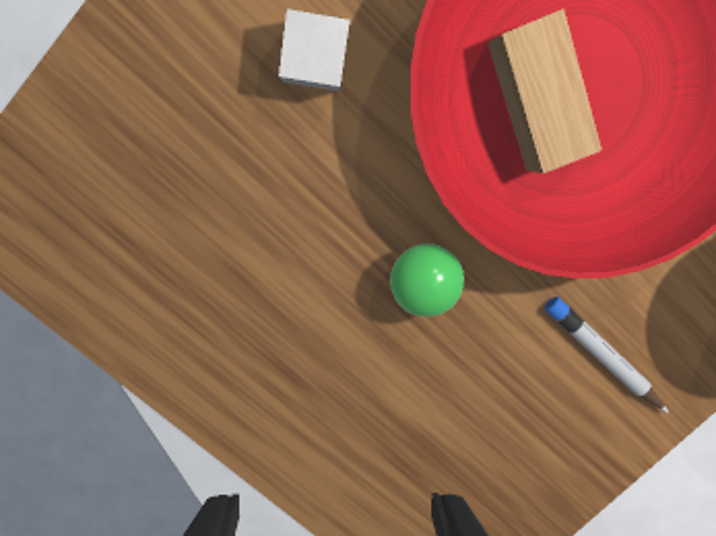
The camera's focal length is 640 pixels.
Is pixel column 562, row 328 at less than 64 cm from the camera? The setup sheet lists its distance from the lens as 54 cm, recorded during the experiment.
Yes.
